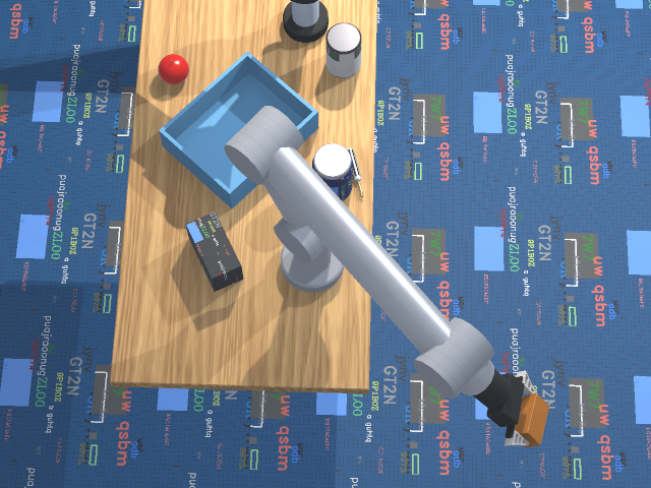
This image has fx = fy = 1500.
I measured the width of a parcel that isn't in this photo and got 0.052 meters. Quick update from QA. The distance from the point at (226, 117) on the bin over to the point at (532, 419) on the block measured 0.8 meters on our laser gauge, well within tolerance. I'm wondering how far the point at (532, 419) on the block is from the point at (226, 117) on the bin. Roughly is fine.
0.8 meters.
